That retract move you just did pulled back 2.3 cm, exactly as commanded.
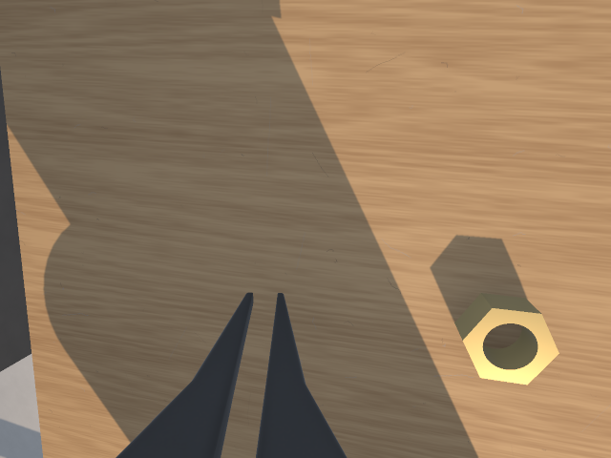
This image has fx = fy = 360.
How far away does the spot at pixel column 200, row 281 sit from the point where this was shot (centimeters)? 15.2
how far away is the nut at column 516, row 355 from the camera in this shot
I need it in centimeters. 12.7
